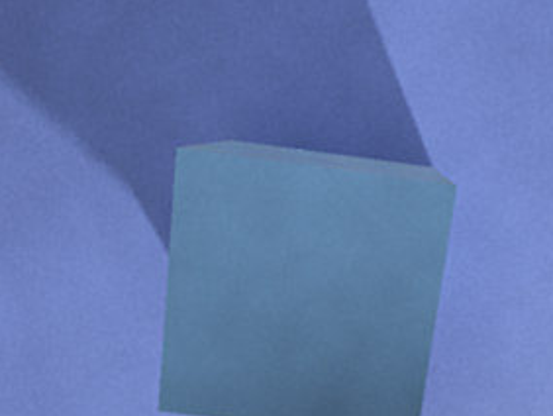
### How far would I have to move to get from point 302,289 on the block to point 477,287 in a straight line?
About 52 mm

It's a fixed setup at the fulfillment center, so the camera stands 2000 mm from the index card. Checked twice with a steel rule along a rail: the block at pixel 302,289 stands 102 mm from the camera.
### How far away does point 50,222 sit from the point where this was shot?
About 148 mm

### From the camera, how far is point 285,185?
About 101 mm

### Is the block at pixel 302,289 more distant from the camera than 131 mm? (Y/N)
N

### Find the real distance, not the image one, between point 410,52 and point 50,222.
About 79 mm

